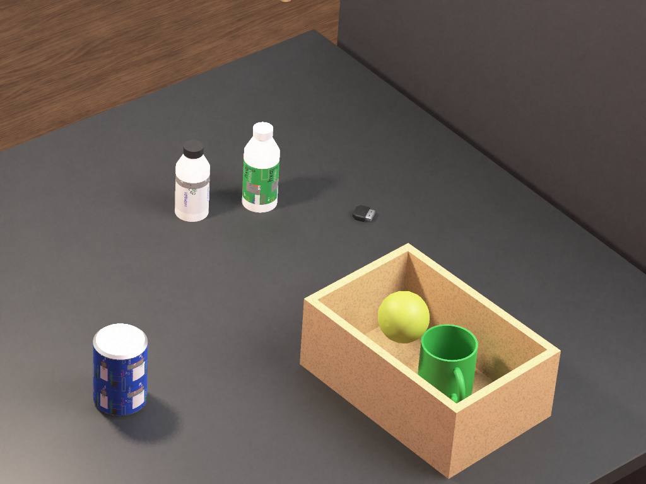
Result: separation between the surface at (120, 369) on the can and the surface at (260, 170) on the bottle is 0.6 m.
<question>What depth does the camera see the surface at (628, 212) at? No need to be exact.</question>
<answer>4.4 m.</answer>
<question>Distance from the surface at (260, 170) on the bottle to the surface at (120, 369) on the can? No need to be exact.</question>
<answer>0.6 m.</answer>
